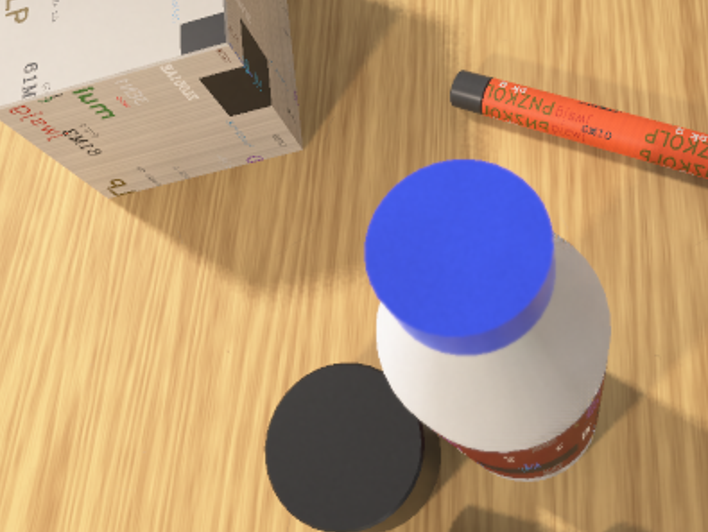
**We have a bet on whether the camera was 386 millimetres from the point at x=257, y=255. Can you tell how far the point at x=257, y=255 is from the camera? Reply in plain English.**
The depth is 311 millimetres.

